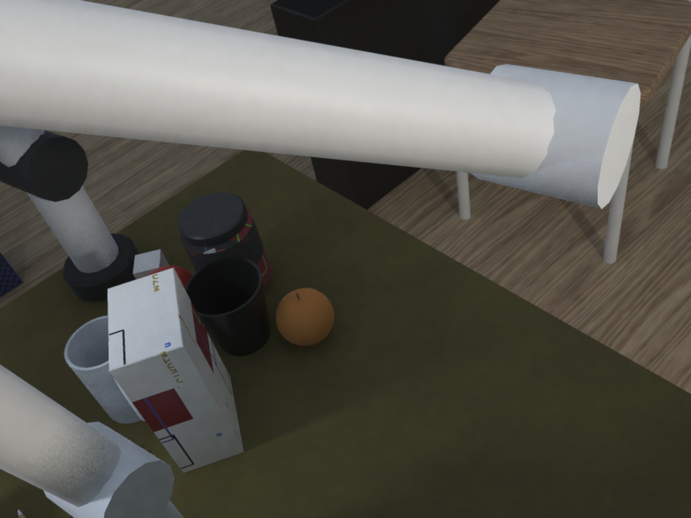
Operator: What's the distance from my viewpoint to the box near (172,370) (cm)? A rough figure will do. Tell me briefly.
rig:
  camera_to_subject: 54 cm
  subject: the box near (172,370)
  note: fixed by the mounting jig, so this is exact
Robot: The box near (172,370) is at a depth of 54 cm.
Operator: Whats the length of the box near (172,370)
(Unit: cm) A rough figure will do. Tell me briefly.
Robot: The span of the box near (172,370) along its longest direction is 19 cm.
